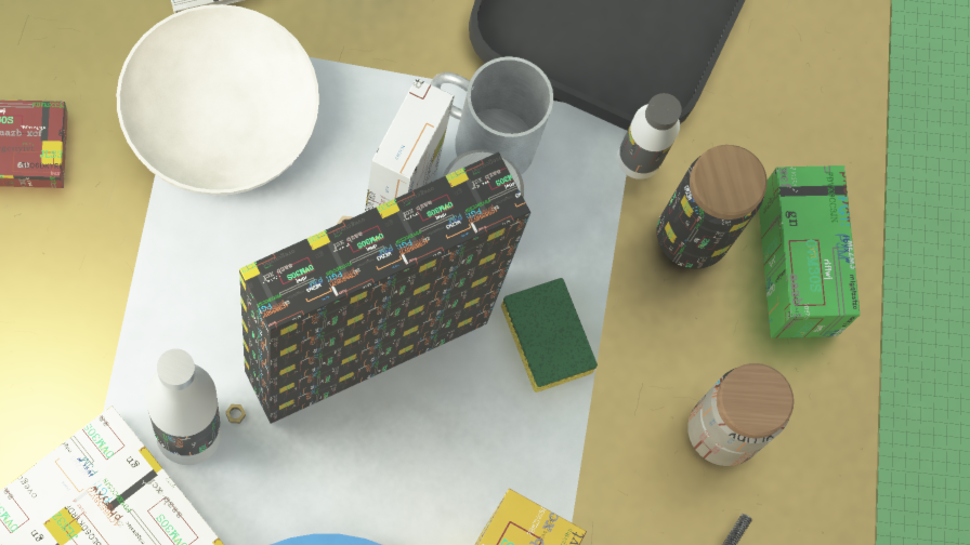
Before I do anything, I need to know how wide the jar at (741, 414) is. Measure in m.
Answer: 0.07 m
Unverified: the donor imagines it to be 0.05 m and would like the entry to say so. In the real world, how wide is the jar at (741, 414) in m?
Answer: 0.07 m
